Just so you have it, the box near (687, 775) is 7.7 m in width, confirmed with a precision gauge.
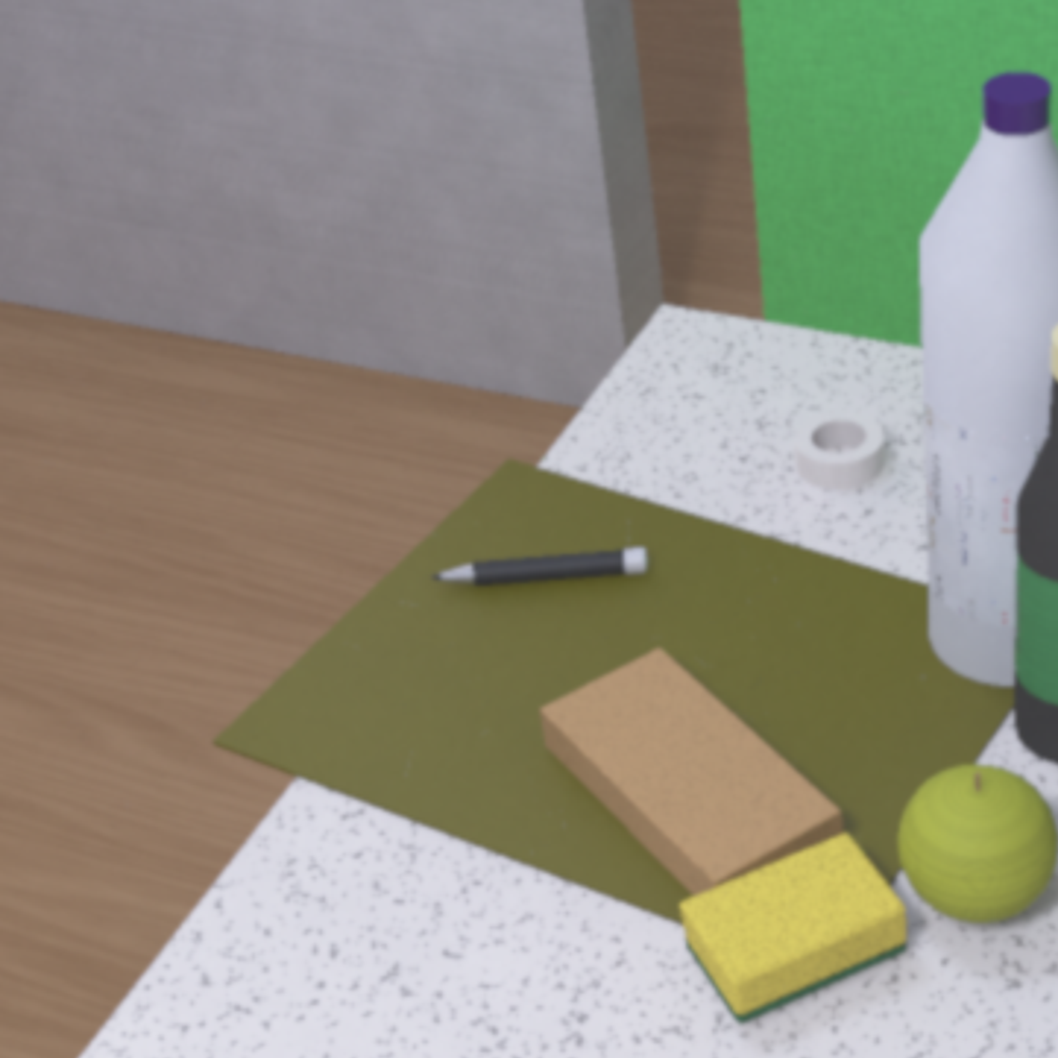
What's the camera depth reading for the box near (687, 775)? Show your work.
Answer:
7.7 m can't be right, so I'll go by the picture.
Real size ≈ 7.7 cm
Endpoints: (632, 831), (740, 723)
Apparent size = √((740 - 632)² + (831 - 723)²) = 153 px
Focal length ≈ 2320 px
Depth = focal length × real size / apparent size = 2320 × 7.7 / 153 = 116.8 cm
